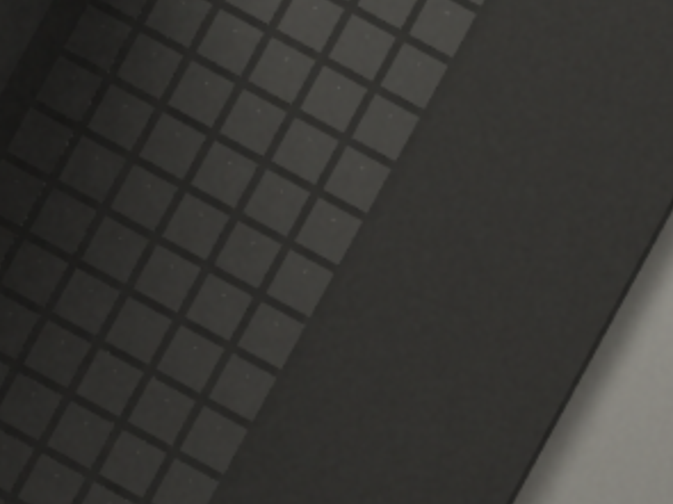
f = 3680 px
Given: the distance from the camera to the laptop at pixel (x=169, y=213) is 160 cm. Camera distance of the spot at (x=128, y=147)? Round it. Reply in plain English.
The camera sees the spot at (x=128, y=147) at a depth of 160 cm.
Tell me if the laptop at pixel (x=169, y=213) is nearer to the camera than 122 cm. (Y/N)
N
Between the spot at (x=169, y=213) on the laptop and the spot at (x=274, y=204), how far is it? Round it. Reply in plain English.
The 3D distance between the spot at (x=169, y=213) on the laptop and the spot at (x=274, y=204) comes to 5 cm.
